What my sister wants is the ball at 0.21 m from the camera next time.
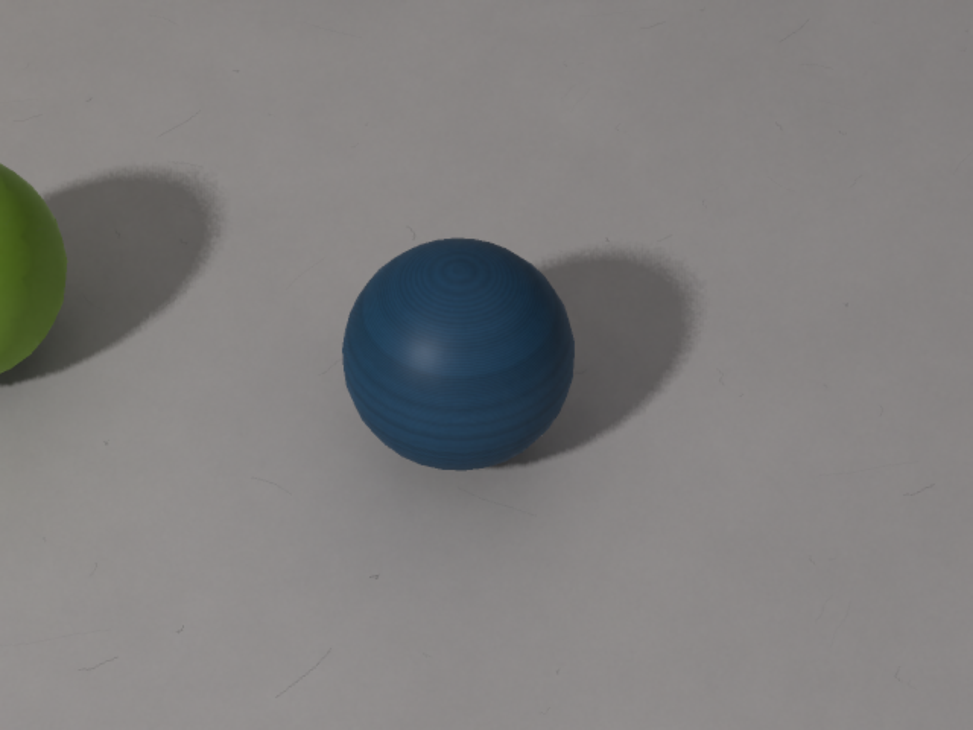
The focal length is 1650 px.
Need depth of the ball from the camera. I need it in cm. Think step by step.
Actual size ≈ 5.5 cm
Edges: (342, 353), (573, 353)
Size in the image = 573 - 342 = 231 px
Depth = focal length * actual size / size in the image = 1650 * 5.5 / 231 = 39.3 cm
